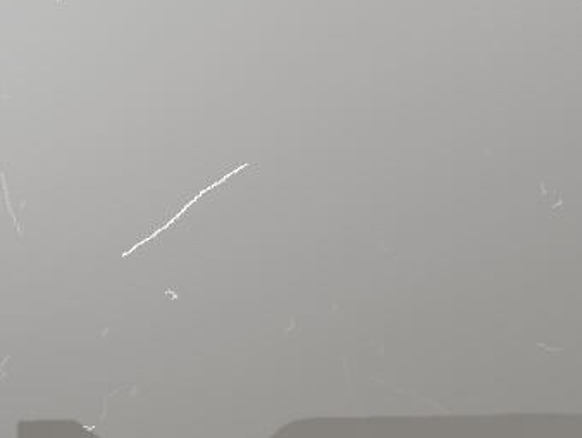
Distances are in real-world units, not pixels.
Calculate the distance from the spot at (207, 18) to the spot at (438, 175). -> About 4.2 cm apart.
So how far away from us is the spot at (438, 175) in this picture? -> About 14.5 cm from the camera.
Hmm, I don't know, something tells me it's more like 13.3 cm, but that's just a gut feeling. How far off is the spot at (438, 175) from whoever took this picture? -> Somewhere near 14.5 cm.
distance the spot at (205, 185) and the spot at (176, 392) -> My estimate is 3.3 cm.
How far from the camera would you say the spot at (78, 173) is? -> 14.1 cm.
